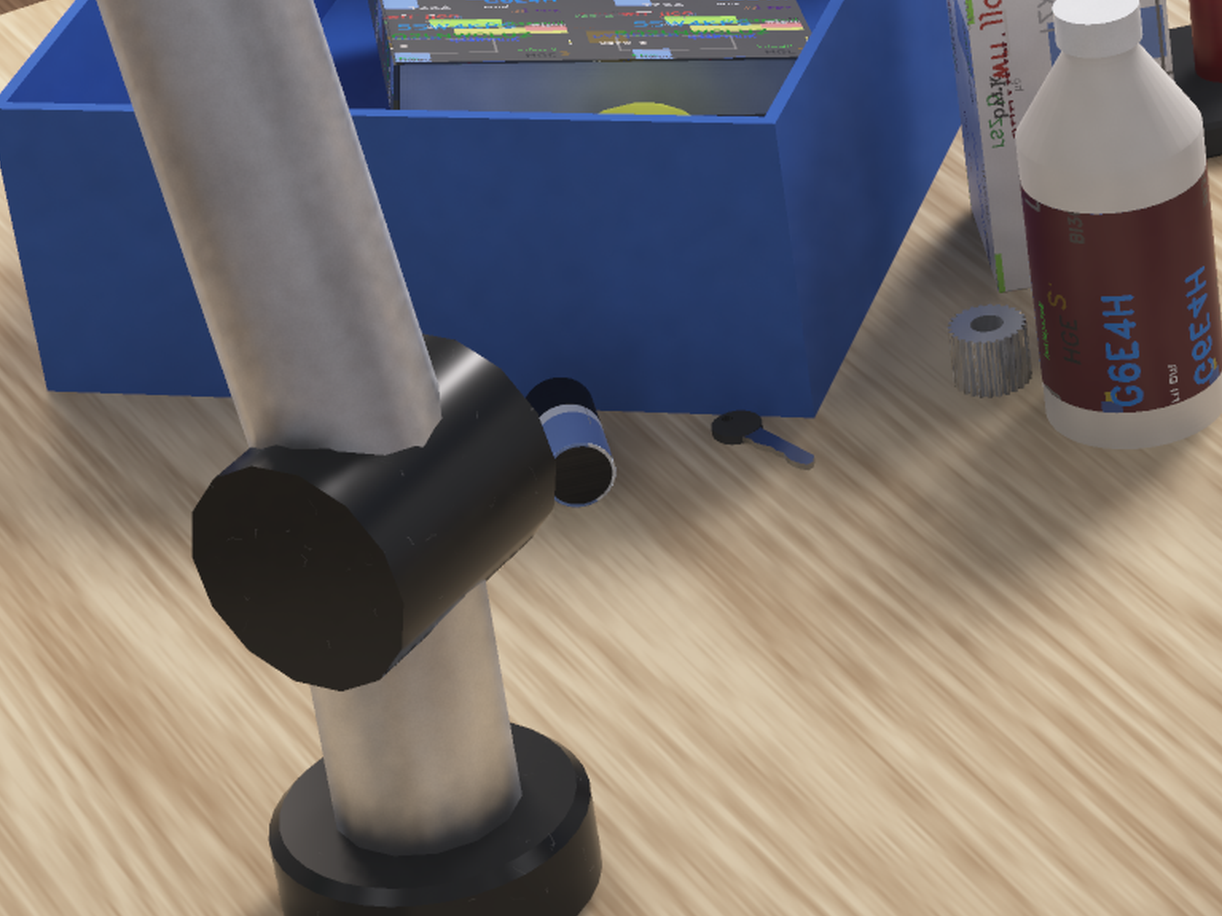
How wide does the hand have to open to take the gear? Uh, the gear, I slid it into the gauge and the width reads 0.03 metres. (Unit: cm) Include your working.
Physical size ≈ 3.0 cm (given)
So the width is 3.0 cm.
